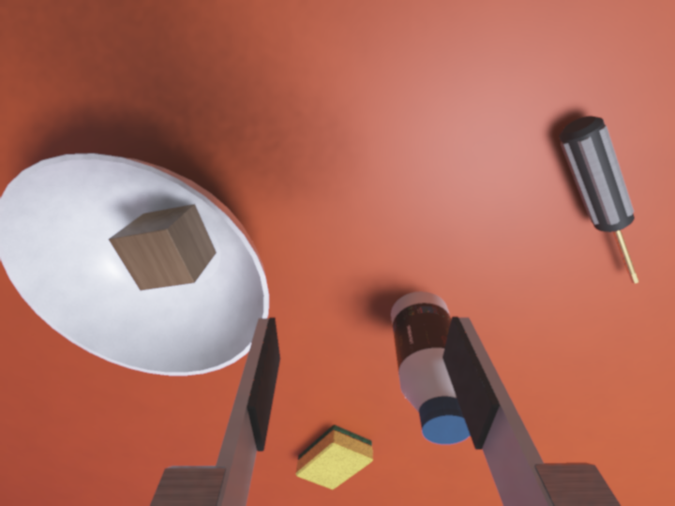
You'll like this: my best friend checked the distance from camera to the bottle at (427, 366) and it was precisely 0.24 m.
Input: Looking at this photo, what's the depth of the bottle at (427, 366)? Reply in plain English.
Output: The stated value is 0.24 m.
